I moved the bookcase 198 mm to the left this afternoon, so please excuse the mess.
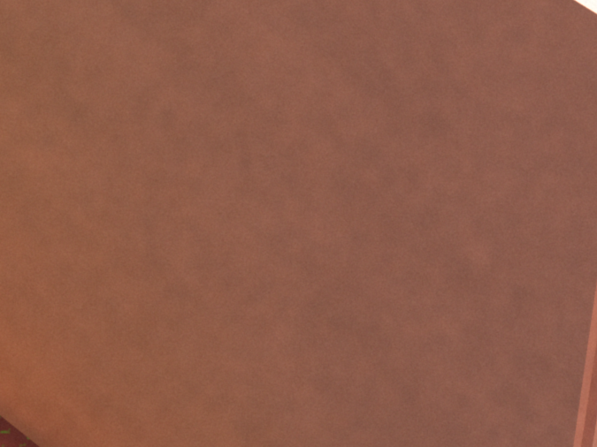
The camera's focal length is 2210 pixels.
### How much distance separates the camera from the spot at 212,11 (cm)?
approx. 57.2 cm

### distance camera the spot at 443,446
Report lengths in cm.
approx. 67 cm

